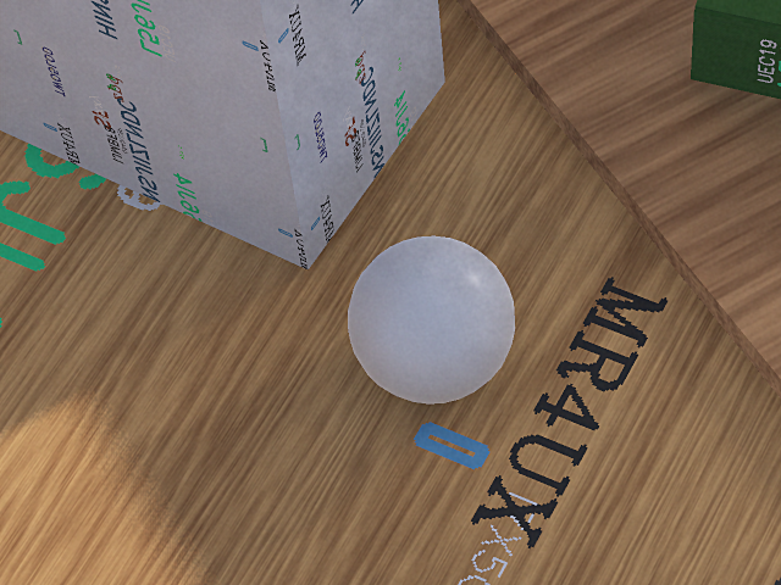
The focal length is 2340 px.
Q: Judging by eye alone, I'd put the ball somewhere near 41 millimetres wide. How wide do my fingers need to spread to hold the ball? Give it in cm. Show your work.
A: Depth ≈ 54.8 cm
Endpoints: (348, 320), (514, 320)
Size in pixels = 514 - 348 = 166 px
Actual size = depth * size in pixels / focal length = 54.8 * 166 / 2340 = 3.9 cm
